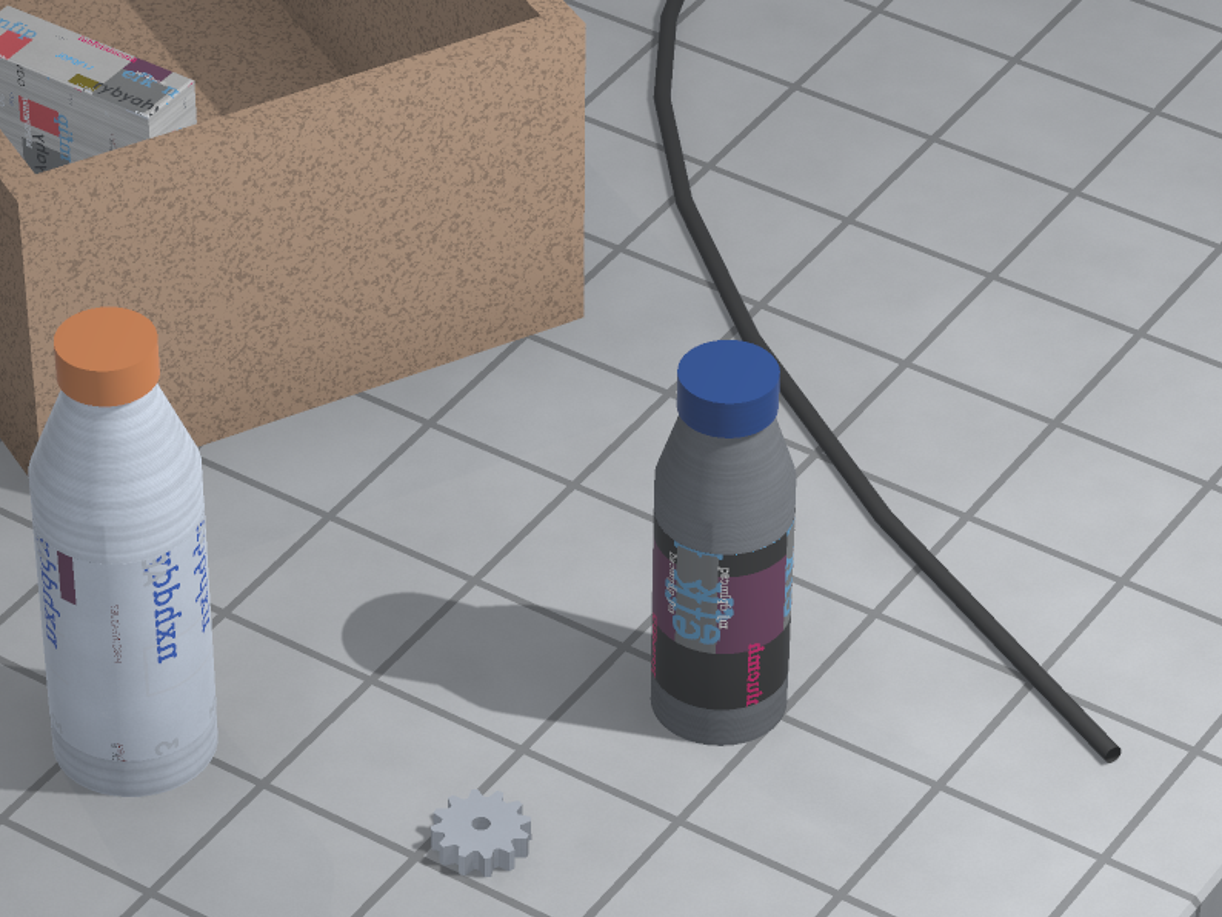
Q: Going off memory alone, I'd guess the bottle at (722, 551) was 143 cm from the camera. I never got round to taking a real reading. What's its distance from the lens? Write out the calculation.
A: Physical span ≈ 4.2 cm
Endpoints: (652, 541), (792, 545)
Apparent span = √((792 - 652)² + (545 - 541)²) = 140 px
Focal length ≈ 5100 px
Distance from the camera = focal length × physical span / apparent span = 5100 × 4.2 / 140 = 153.0 cm
